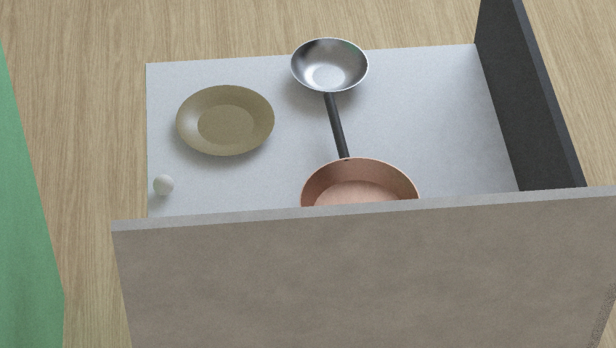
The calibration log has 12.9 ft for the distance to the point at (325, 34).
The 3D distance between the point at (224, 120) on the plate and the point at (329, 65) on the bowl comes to 0.9 ft.
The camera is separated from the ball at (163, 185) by 7.4 ft.
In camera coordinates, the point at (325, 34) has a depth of 12.9 ft.
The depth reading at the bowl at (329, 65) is 8.3 ft.
